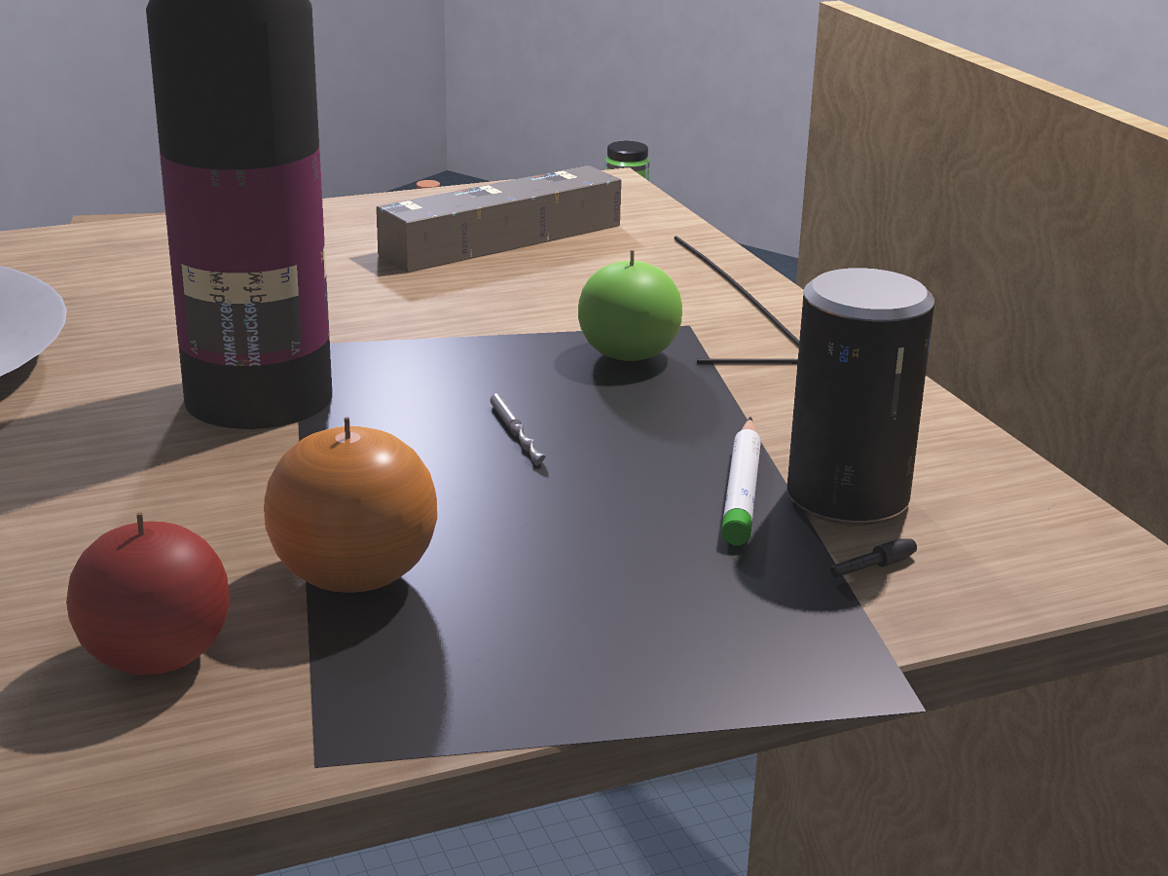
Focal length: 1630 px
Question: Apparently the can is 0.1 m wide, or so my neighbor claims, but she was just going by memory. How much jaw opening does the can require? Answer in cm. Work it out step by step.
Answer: Depth ≈ 83.8 cm
Opposite edges: (795, 391), (922, 402)
Apparent size = √((922 - 795)² + (402 - 391)²) = 127 px
Real size = depth × apparent size / focal length = 83.8 × 127 / 1630 = 6.5 cm
